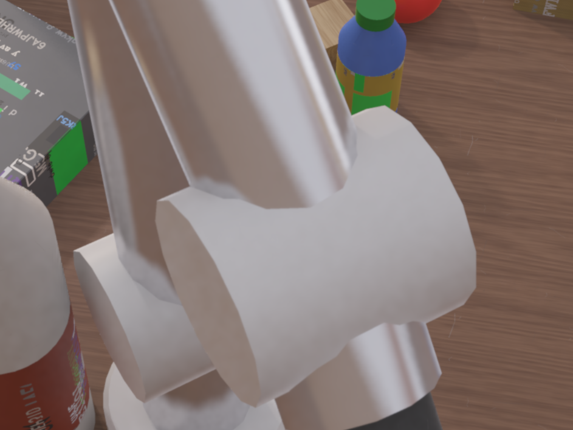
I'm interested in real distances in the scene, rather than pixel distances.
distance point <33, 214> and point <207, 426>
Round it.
9 inches
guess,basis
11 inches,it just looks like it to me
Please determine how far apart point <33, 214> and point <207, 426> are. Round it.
9 inches
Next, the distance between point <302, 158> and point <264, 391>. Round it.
4 inches
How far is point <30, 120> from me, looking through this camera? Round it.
40 inches
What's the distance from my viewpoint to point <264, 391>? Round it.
22 inches
